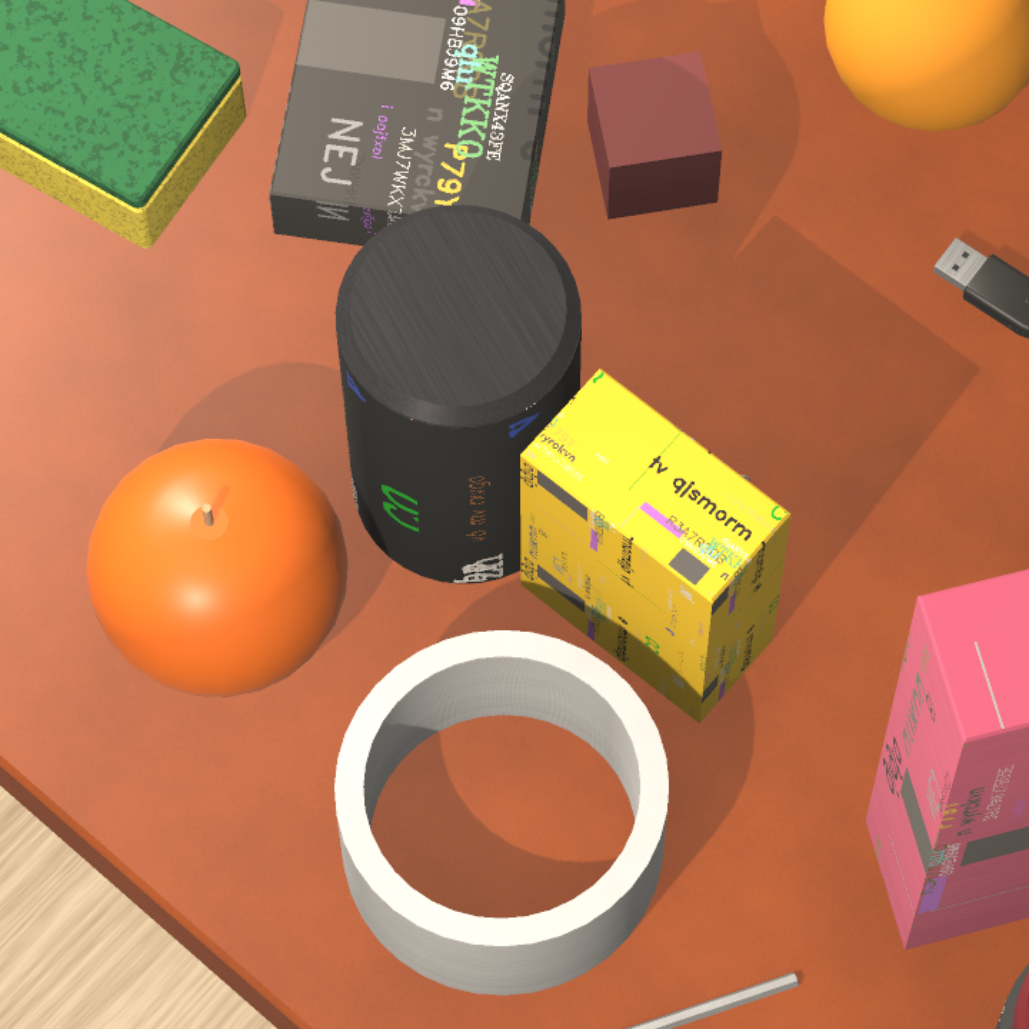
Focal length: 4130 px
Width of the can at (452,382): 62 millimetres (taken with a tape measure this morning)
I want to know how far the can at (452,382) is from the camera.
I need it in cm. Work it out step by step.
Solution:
True size = 6.2 cm (as stated)
Endpoints: (343, 394), (575, 394)
Size in the image = 575 - 343 = 232 px
Distance = focal length * true size / size in the image = 4130 * 6.2 / 232 = 110.4 cm
